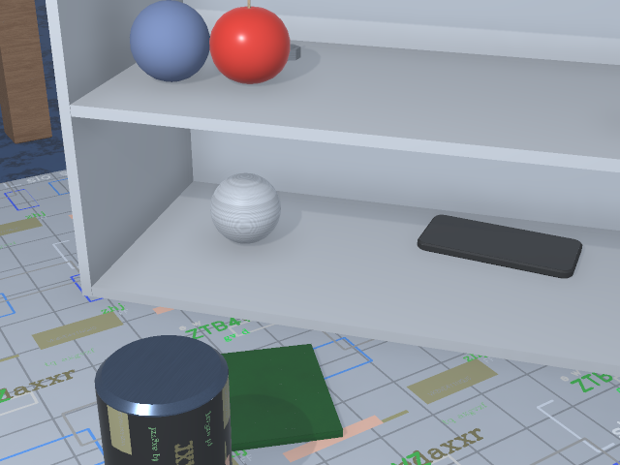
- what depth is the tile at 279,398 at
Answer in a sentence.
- The camera is 63.8 centimeters from the tile at 279,398.
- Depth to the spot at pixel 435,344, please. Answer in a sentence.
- It's about 70.6 centimeters away.
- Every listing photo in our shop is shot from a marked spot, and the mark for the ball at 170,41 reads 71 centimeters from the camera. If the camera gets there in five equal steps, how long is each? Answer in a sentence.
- That comes to 14.2 centimeters.
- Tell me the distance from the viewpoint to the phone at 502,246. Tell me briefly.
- Depth: 82.9 centimeters.
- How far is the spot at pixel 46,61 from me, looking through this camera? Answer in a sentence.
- The depth is 376.1 centimeters.
